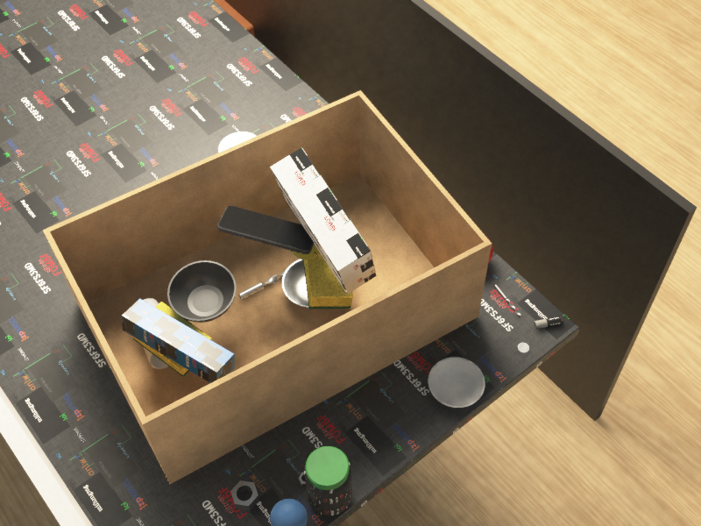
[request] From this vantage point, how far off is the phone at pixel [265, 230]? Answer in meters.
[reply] 1.56 m, roughly.
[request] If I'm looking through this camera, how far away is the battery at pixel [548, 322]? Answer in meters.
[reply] About 1.63 m from the camera.
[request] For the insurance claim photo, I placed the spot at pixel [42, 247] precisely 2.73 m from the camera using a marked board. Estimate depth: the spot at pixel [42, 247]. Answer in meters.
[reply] The answer is 2.73 m.
